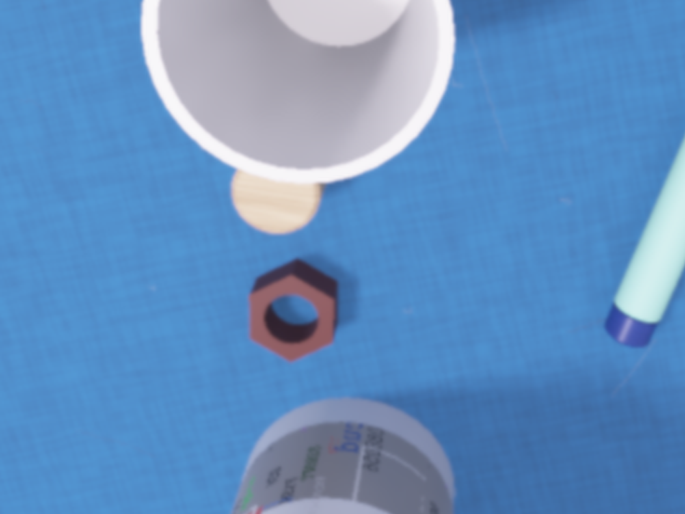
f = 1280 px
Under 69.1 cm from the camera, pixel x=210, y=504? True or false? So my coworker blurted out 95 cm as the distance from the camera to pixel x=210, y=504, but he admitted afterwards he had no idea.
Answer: true
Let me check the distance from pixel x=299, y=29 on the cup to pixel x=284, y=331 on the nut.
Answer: 9.6 cm
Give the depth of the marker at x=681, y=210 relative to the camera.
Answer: 36.7 cm
